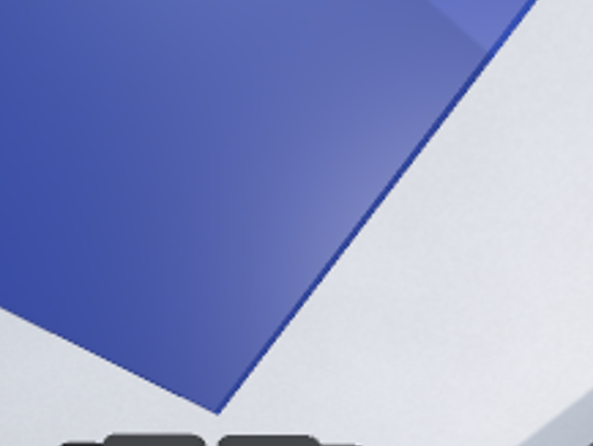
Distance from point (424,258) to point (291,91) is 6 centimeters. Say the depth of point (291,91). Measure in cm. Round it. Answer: 4 centimeters
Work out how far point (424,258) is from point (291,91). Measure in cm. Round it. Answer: 6 centimeters
